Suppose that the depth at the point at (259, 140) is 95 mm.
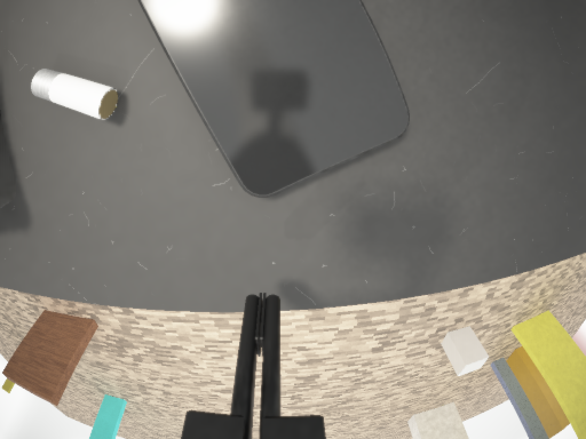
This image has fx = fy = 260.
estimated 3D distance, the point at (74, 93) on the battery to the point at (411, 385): 2416 mm
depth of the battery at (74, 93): 73 mm
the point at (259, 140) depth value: 95 mm
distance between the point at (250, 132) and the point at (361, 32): 57 mm
